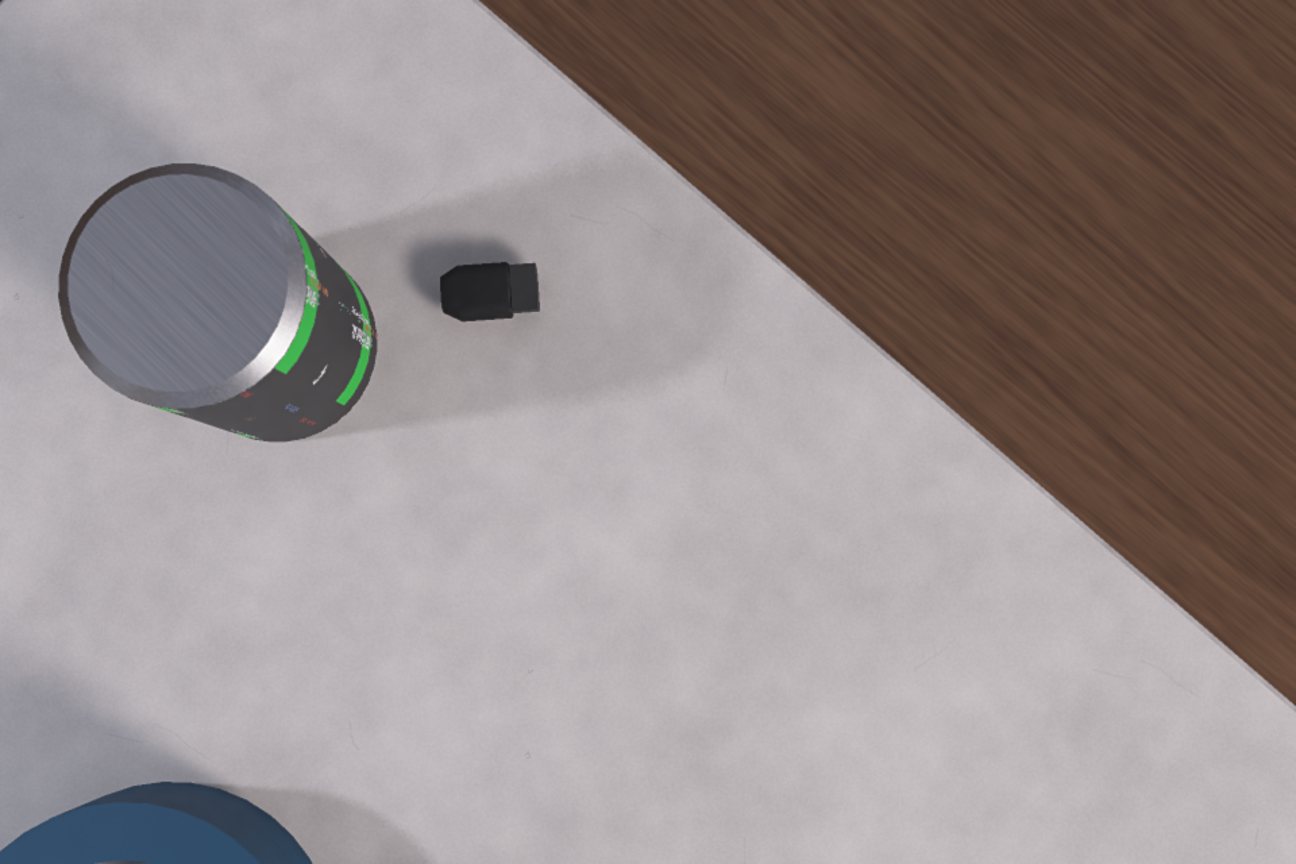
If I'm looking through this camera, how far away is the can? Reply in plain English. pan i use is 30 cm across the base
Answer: Approximately 42.8 cm.
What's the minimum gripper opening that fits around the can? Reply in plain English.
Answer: My estimate is 6.4 cm.
